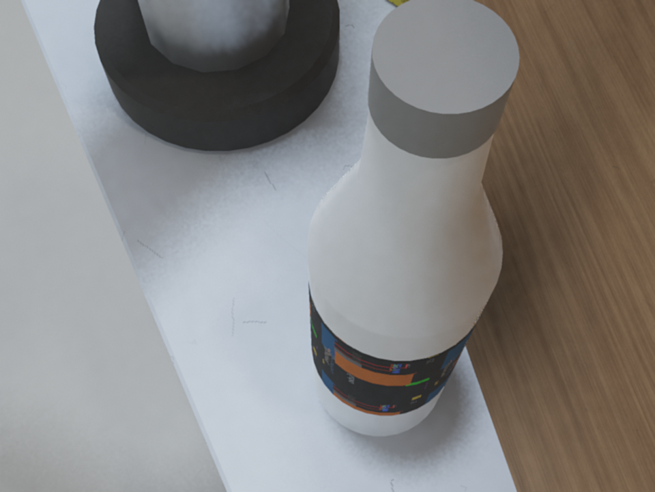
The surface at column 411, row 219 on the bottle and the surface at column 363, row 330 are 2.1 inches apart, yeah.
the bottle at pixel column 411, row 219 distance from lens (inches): 8.1
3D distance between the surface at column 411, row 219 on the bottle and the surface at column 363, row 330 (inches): 2.1
